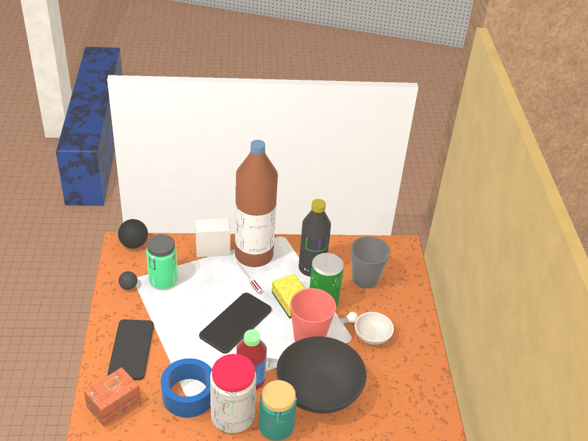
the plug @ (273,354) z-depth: 1.64 meters
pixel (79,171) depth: 2.81 meters
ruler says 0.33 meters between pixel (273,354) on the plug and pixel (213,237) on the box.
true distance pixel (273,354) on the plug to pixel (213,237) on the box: 0.33 meters
